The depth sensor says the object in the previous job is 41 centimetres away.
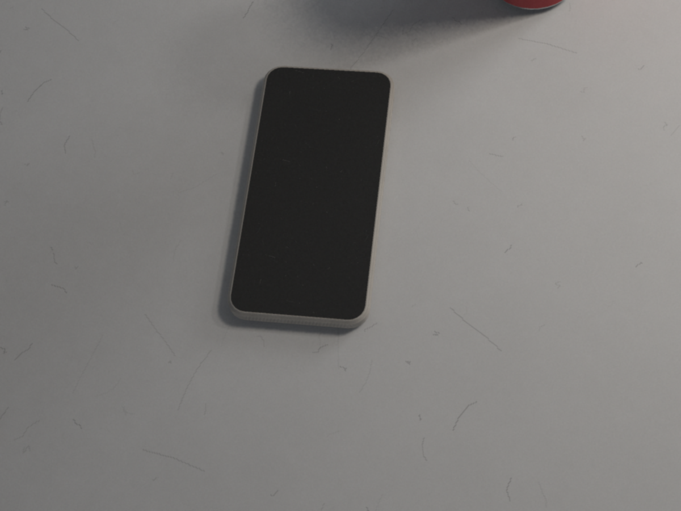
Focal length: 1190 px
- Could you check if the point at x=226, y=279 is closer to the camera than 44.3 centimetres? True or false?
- False.
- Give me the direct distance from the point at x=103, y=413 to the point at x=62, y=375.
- 3 centimetres.
